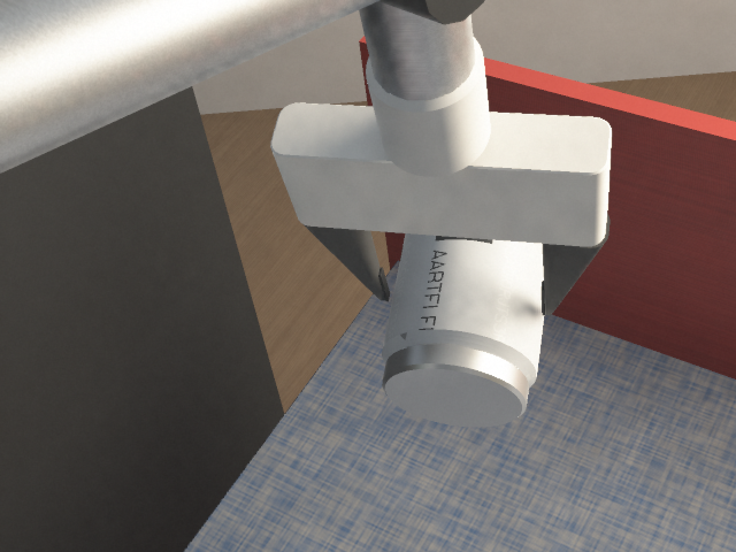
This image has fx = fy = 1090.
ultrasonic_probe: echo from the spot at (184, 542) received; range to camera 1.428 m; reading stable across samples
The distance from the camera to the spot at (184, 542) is 1.428 m.
